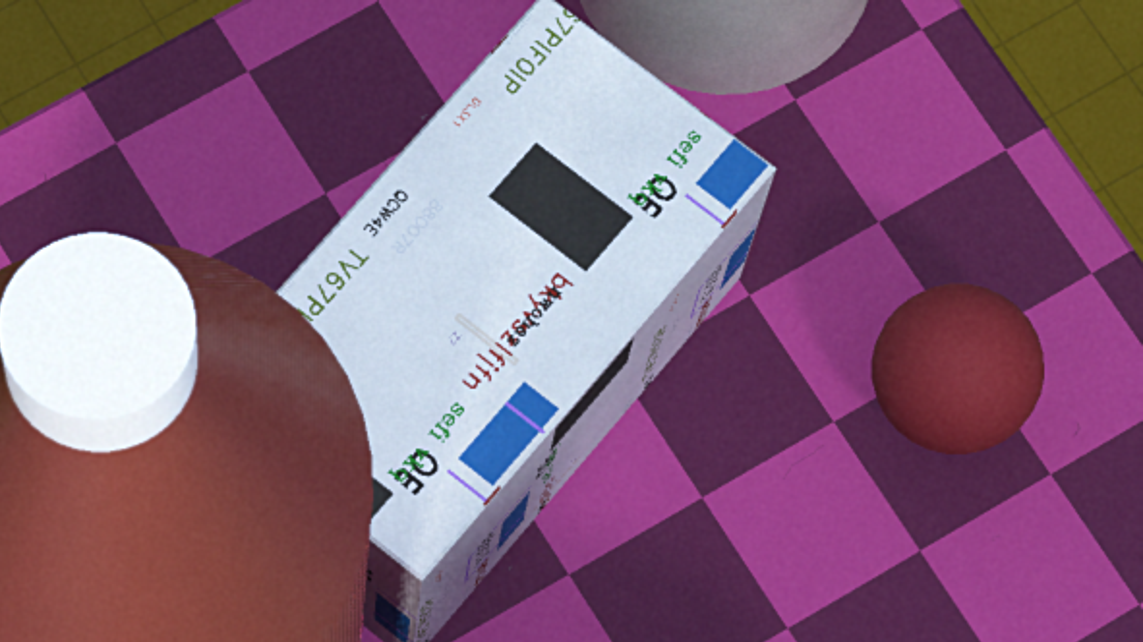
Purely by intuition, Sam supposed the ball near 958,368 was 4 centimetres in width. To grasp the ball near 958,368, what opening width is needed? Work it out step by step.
Distance ~ 87.4 cm
Endpoints: (873, 369), (1043, 369)
Size in pixels = 1043 - 873 = 170 px
Focal length ~ 3790 px
True size = distance * size in pixels / focal length = 87.4 * 170 / 3790 = 3.9 cm
